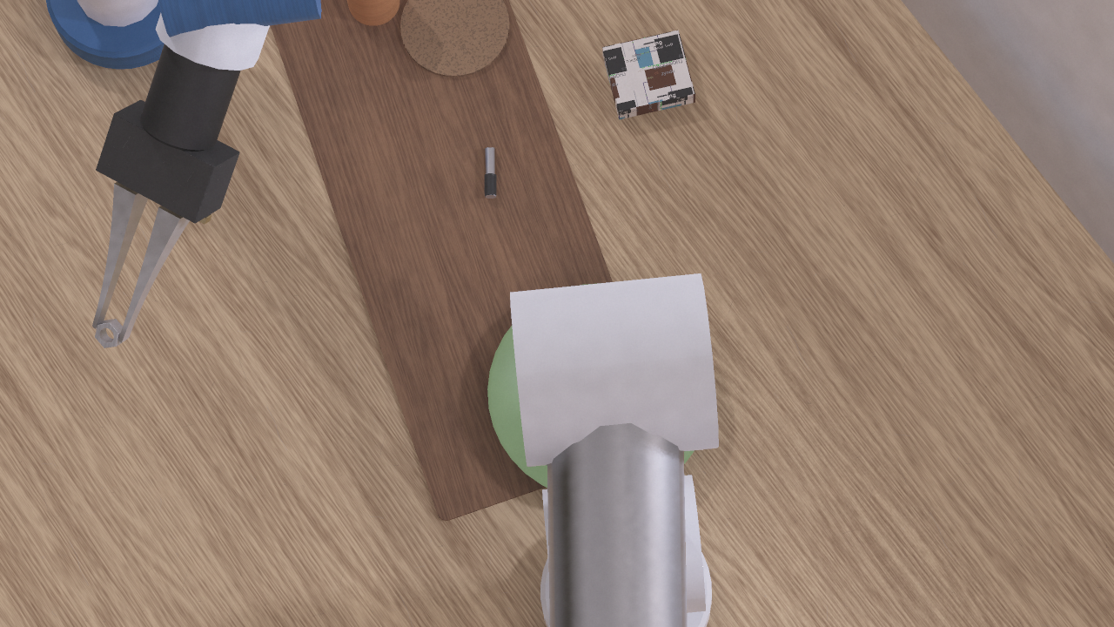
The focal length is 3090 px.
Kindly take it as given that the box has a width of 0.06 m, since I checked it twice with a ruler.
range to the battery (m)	2.35
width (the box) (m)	0.06
